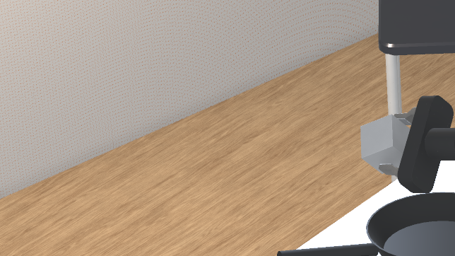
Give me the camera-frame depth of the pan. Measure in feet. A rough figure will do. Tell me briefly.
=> 13 ft.
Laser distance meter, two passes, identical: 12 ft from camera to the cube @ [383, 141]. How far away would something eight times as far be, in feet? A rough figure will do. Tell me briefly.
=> That comes to 96 ft.
